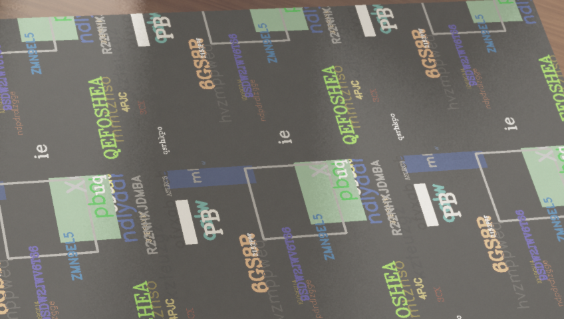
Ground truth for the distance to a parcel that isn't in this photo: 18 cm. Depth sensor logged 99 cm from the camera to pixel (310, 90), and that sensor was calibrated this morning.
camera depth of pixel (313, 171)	96 cm
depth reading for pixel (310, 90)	99 cm
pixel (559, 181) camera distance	99 cm
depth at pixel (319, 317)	90 cm
